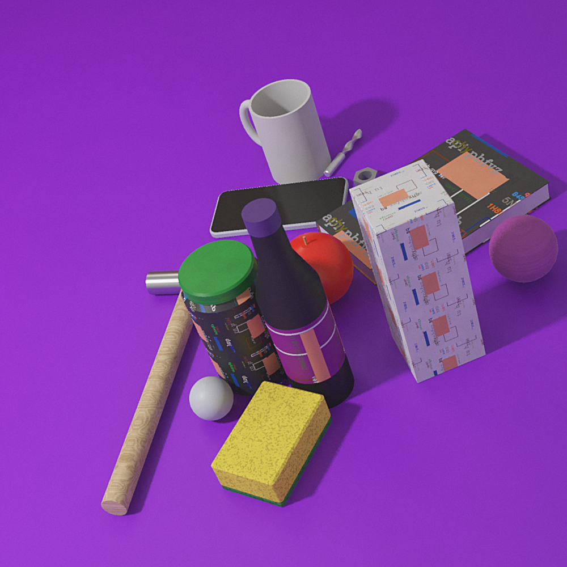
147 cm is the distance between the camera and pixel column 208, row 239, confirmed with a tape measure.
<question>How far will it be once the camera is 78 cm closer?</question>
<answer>69 cm.</answer>
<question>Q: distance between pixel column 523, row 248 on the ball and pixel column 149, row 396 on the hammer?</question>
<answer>~45.9 cm.</answer>
